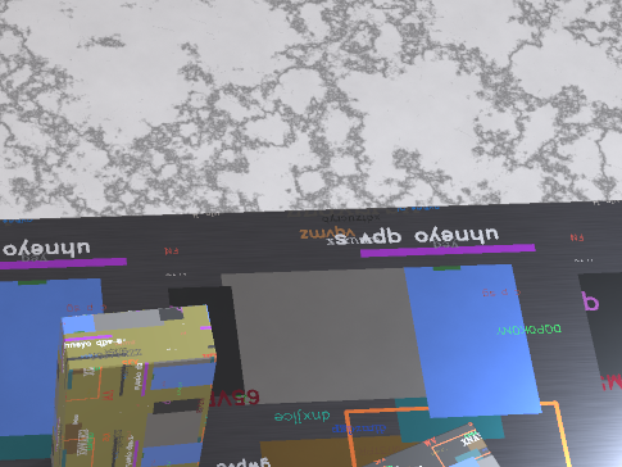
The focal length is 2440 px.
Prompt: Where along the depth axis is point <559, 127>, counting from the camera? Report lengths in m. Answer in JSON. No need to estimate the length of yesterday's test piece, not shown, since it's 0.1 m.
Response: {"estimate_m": 2.69}

